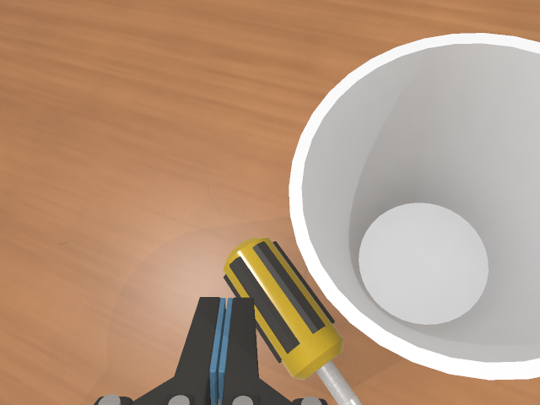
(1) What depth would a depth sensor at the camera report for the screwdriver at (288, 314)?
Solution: 152 mm
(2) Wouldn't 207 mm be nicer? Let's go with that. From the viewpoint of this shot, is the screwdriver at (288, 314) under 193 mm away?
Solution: Yes
